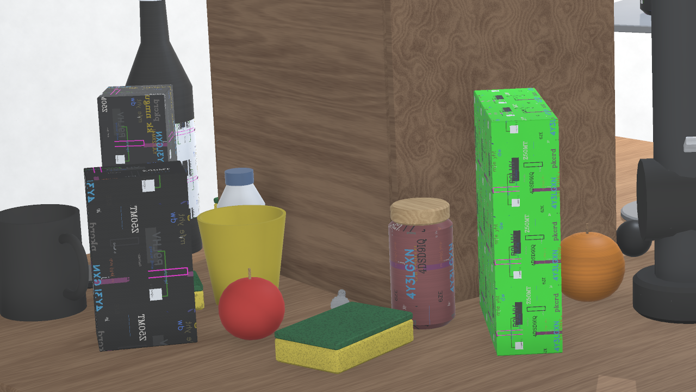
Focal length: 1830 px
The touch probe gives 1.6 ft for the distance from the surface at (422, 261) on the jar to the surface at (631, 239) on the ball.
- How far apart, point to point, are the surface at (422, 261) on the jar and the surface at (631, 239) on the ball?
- It comes to 1.6 ft.
